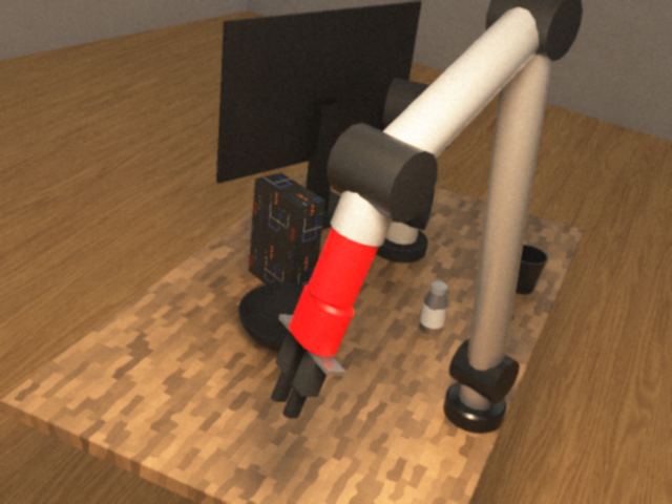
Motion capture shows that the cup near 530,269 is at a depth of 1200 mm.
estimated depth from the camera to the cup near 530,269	1200 mm
